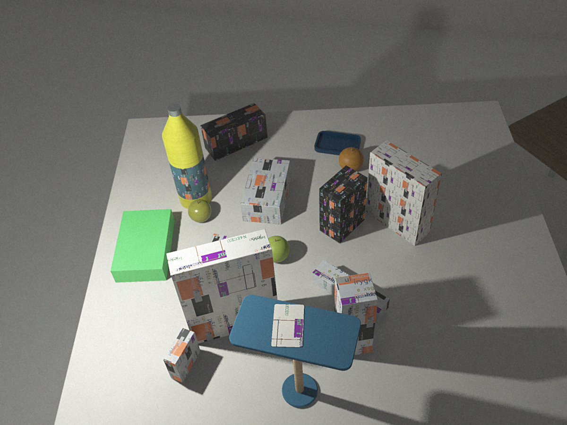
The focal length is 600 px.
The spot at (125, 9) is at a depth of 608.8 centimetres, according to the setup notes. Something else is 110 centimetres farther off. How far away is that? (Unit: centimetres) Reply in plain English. That would be 718.8 centimetres.
